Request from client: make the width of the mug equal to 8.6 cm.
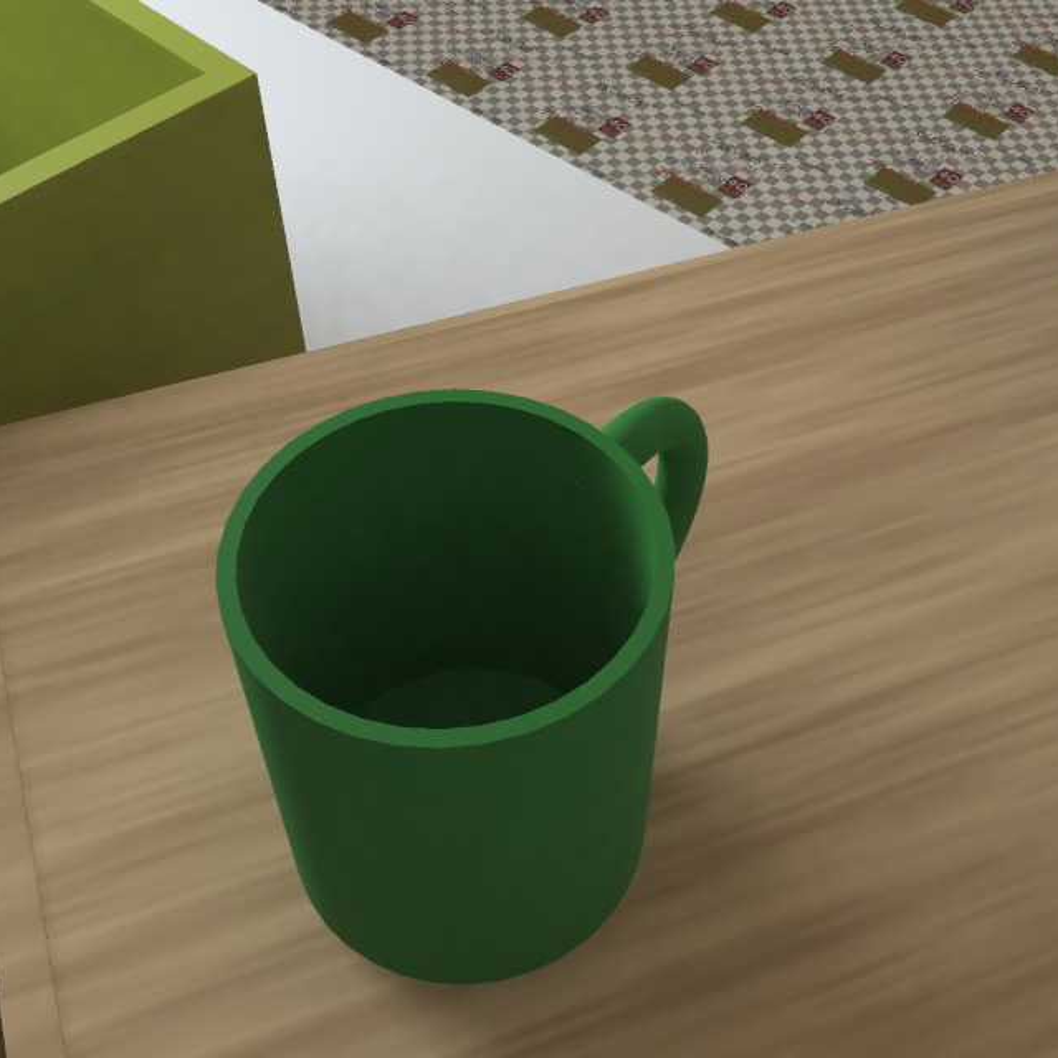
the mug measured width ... 6.8 cm
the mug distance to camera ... 28.6 cm
